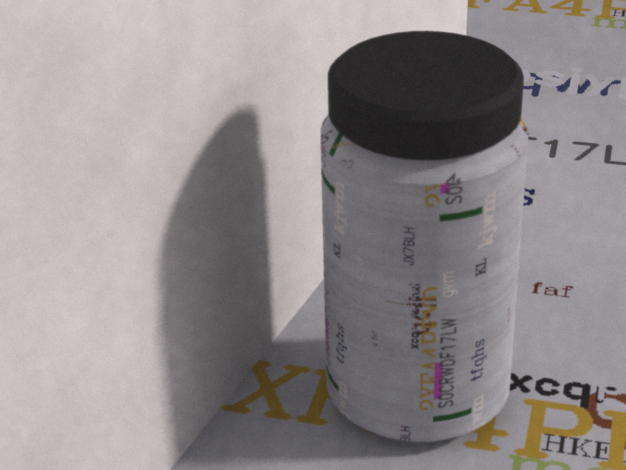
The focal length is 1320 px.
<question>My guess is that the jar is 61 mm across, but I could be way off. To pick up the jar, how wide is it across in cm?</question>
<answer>about 5.8 cm</answer>
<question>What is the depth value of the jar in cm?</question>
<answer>about 36.7 cm</answer>
